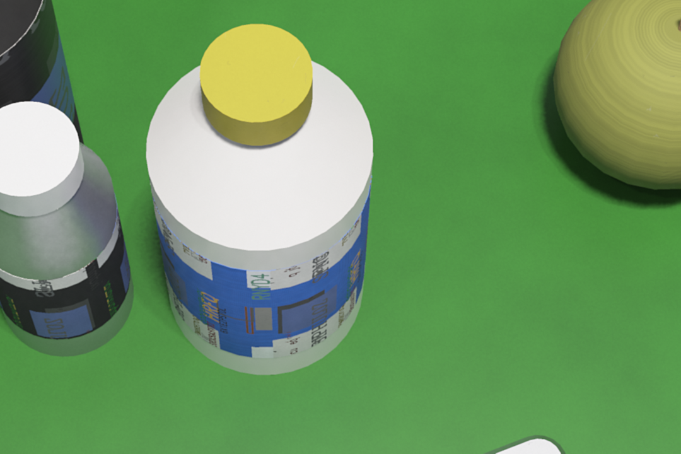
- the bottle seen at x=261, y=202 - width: 6.2 centimeters
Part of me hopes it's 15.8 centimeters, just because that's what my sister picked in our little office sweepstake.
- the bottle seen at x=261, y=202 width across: 6.2 centimeters
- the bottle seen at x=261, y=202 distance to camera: 50.6 centimeters
